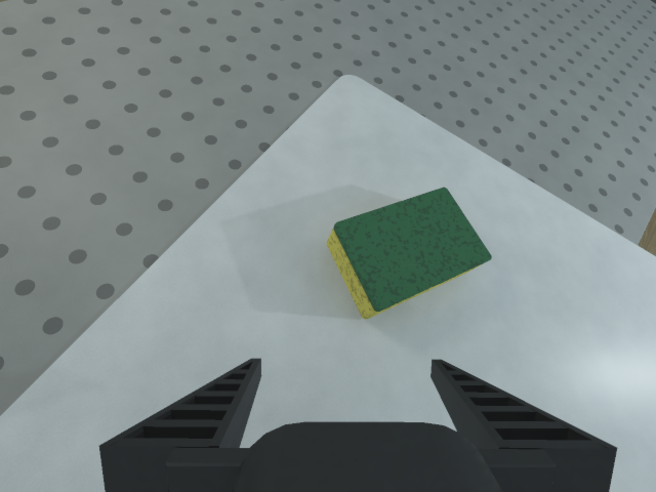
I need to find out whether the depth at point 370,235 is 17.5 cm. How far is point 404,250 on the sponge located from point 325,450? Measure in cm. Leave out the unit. 15.7
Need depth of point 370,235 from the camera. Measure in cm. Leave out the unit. 21
